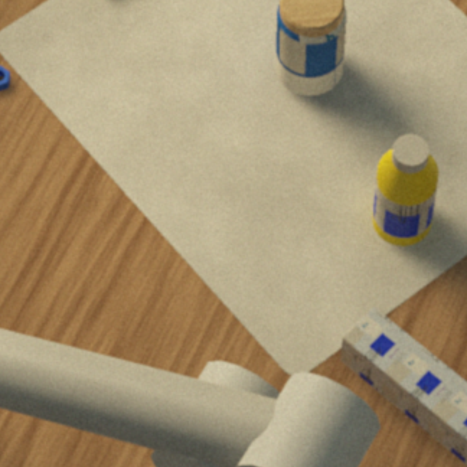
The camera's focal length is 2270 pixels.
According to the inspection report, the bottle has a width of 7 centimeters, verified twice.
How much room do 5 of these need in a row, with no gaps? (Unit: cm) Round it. 35 centimeters.
